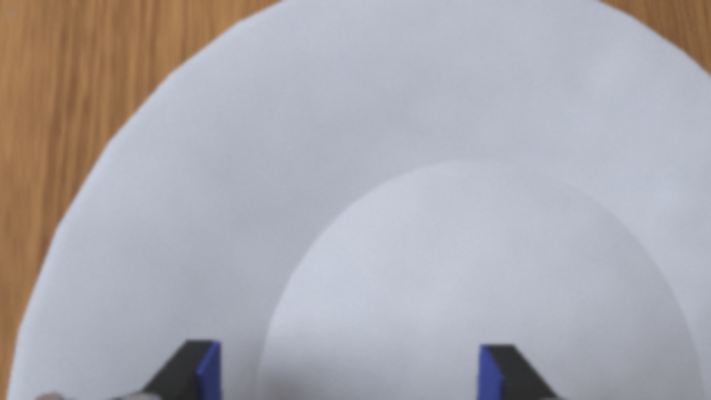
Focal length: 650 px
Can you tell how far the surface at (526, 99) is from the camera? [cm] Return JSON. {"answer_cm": 20.5}
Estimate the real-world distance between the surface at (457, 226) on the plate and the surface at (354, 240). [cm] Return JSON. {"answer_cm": 3.3}
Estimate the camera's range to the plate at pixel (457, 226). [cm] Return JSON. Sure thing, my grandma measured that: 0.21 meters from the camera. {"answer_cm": 21}
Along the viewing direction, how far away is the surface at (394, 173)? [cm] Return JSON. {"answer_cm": 20.6}
